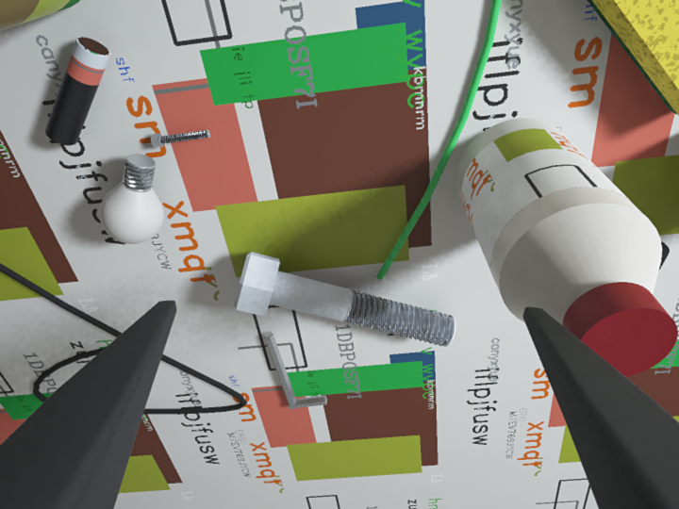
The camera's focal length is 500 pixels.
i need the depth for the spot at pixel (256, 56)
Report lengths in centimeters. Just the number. 23.2
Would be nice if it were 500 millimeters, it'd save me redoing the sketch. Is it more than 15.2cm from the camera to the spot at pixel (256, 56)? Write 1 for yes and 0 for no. 1
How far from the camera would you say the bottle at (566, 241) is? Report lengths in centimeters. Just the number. 17.2
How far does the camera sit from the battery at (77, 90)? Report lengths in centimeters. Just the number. 22.7
